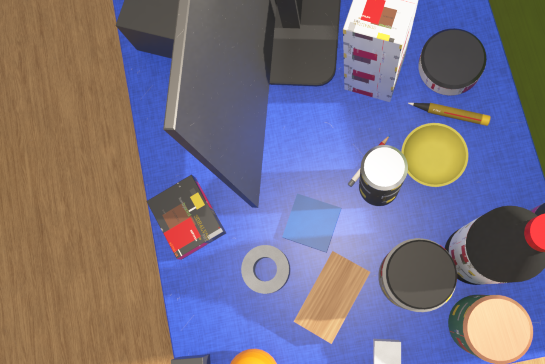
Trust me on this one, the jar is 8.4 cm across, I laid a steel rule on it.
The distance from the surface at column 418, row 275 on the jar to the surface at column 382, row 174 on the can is 11.8 cm.
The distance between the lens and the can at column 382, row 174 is 67.7 cm.
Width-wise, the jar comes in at 8.4 cm.
